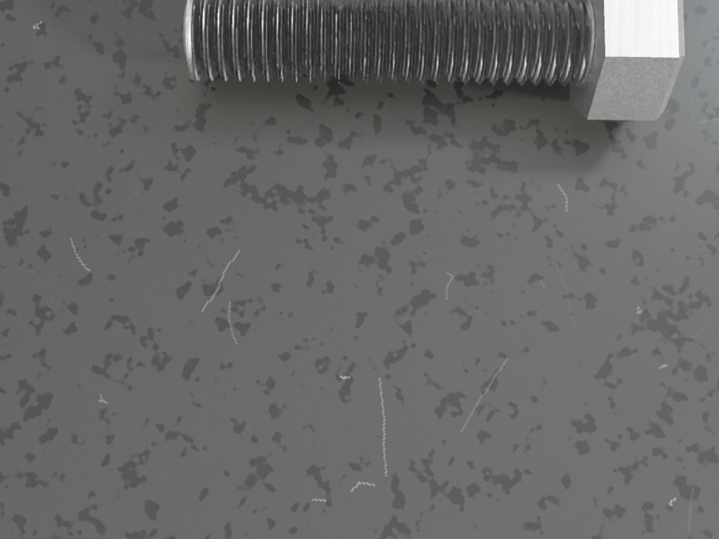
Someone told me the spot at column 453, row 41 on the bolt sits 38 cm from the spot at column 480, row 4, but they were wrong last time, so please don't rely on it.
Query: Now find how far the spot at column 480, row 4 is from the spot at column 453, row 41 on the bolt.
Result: 1.2 cm
